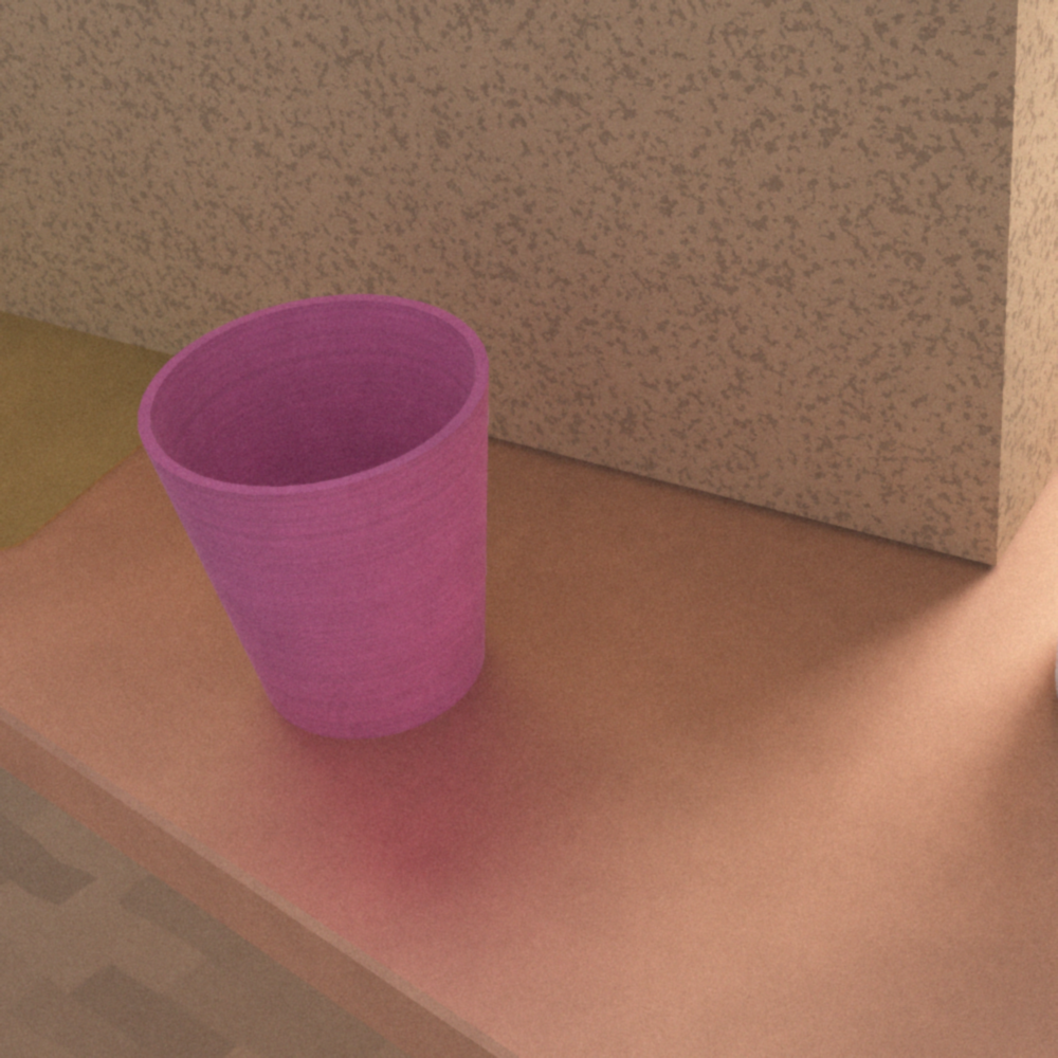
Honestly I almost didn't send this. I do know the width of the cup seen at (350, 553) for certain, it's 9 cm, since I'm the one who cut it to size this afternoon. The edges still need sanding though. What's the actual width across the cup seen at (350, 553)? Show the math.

Actual size = 9.0 cm (from the question)
No estimate is needed, so the answer is 9.0 cm.
